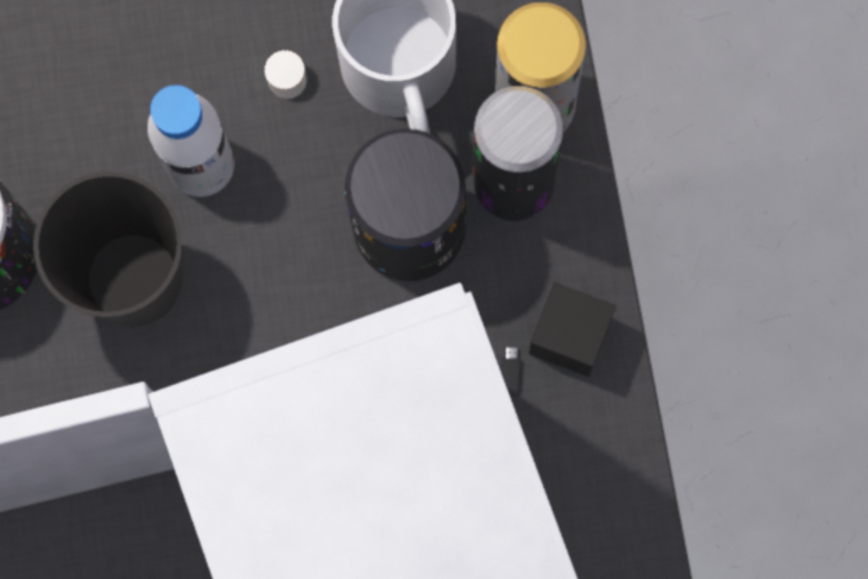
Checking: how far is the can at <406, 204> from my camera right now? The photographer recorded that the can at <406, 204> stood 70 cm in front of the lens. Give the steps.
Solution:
Distance ≈ 70.0 cm (given)
There's nothing to calculate: the depth is 70.0 cm.
